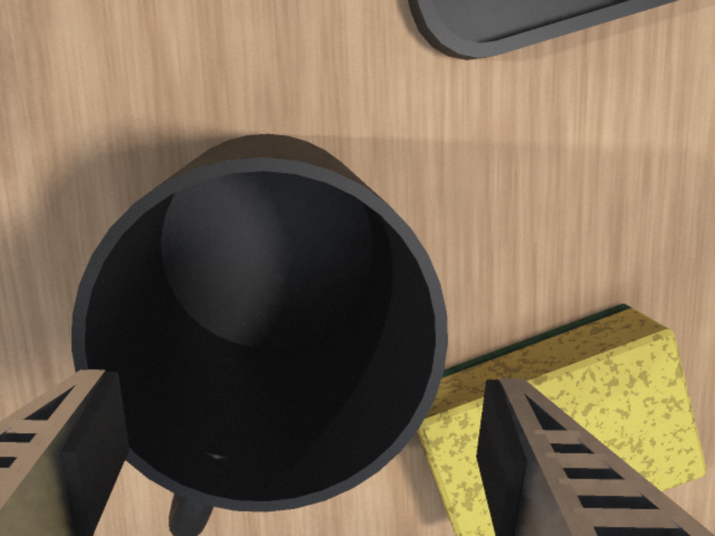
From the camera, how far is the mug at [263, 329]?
0.276 m
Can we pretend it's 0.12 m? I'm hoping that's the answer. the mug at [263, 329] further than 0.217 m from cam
yes
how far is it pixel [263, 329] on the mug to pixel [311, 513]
0.089 m
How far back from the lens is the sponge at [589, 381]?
0.262 m
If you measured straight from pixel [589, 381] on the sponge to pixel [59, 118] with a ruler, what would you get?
0.221 m
